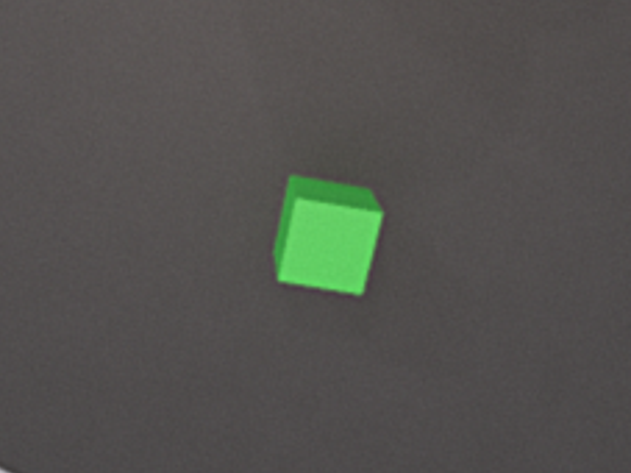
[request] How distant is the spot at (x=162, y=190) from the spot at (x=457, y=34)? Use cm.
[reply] 11.2
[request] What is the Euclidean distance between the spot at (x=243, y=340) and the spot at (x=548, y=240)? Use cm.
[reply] 11.6
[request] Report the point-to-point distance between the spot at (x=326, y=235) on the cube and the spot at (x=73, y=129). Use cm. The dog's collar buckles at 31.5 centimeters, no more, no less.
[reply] 9.4
